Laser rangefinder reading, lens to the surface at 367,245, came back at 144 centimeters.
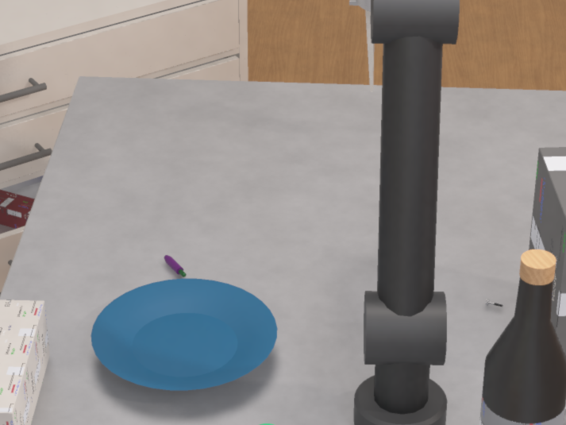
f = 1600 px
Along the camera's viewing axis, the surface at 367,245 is 144 centimeters out.
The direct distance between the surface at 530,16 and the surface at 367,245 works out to 154 centimeters.
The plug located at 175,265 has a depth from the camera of 140 centimeters.
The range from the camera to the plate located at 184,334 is 132 centimeters.
